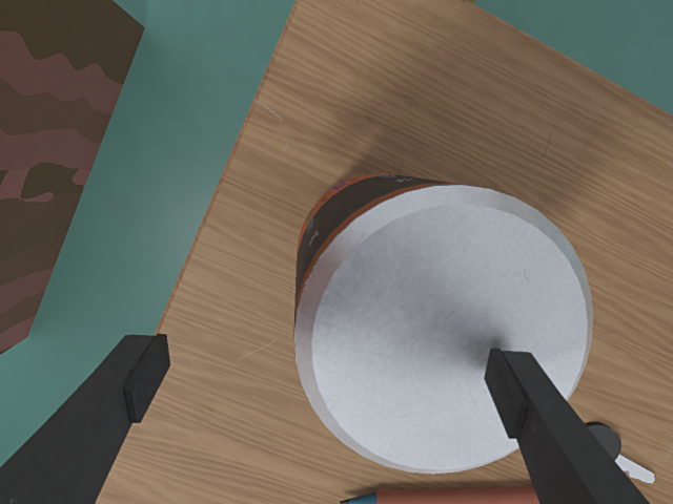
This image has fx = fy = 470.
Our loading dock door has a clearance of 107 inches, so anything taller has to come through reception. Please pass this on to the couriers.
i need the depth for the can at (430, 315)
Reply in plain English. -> The depth of the can at (430, 315) is 4 inches.
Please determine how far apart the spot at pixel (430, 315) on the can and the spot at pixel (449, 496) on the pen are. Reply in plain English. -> As the crow flies, the spot at pixel (430, 315) on the can to the spot at pixel (449, 496) on the pen is 7 inches.
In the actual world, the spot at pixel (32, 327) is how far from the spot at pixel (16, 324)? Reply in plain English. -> From the spot at pixel (32, 327) to the spot at pixel (16, 324) it is 3 inches.
